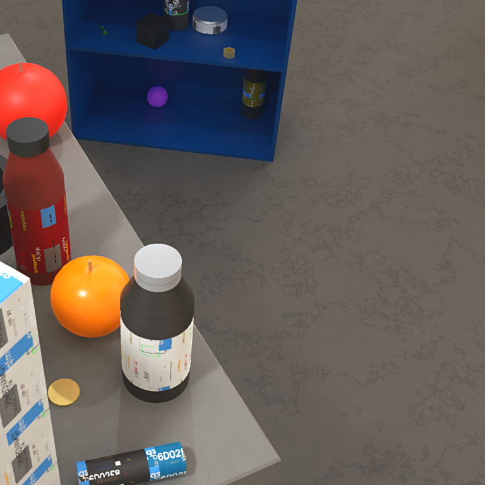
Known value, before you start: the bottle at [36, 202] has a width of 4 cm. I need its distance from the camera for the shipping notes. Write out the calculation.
True size = 4.0 cm (from the question)
Edges: (6, 204), (65, 198)
Size in the image = √((65 - 6)² + (204 - 198)²) = 59 px
Focal length ≈ 800 px
Distance from the camera = focal length · true size / size in the image = 800 · 4.0 / 59 = 54.2 cm
